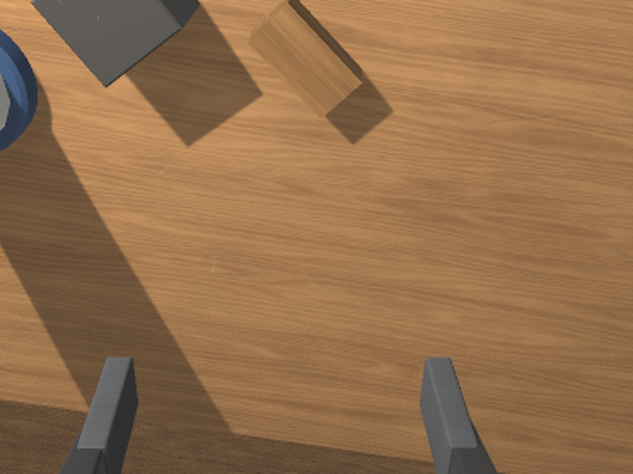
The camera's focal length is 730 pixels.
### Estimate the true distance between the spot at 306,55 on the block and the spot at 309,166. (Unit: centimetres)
8.8cm.

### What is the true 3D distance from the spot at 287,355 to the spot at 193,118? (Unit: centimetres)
20.7cm.

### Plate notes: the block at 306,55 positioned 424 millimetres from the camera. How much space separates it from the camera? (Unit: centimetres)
42.4cm.

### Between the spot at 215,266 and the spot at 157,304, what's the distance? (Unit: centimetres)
6cm.

